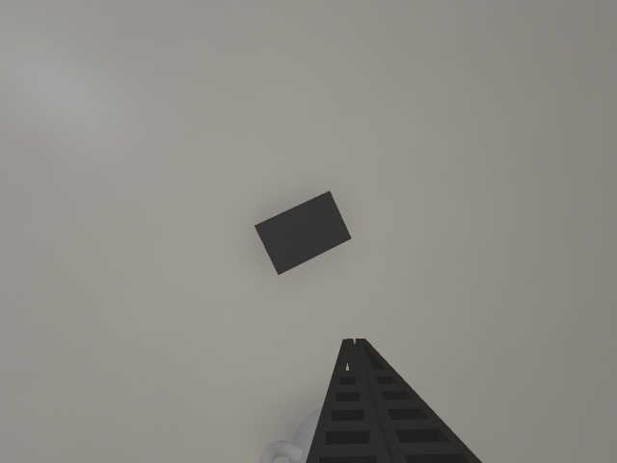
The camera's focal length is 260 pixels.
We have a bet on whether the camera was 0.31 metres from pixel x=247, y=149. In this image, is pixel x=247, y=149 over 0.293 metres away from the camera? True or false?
False
